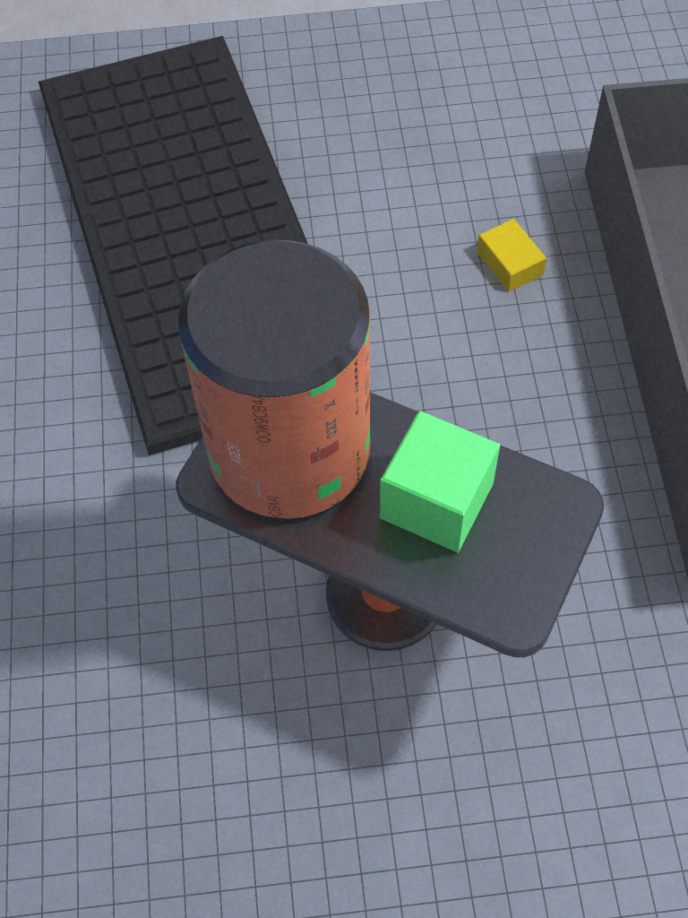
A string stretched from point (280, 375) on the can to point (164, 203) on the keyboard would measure 35 cm.
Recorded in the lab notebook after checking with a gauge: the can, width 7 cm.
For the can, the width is 7 cm.
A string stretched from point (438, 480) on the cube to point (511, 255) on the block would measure 27 cm.
